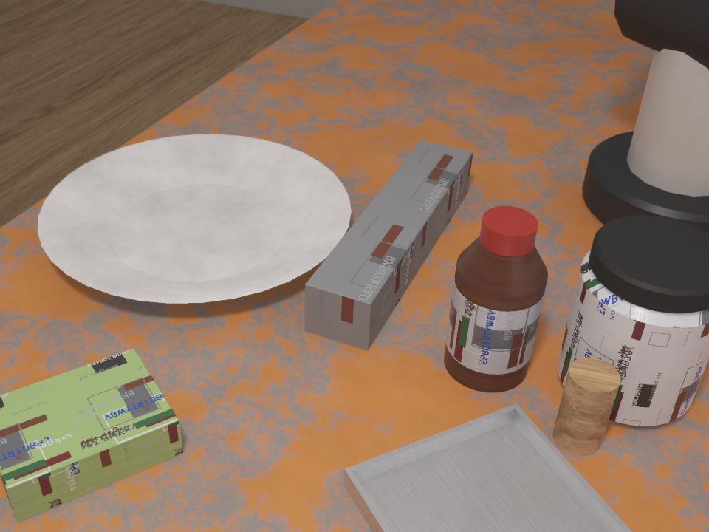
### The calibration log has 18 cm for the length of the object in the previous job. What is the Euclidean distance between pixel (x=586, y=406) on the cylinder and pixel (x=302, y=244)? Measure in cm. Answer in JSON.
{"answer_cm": 23.8}

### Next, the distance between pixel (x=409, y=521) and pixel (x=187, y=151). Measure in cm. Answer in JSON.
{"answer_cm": 37.8}

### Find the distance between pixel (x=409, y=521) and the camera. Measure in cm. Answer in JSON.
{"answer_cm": 42.3}

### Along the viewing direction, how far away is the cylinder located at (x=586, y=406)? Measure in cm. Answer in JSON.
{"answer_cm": 44.4}

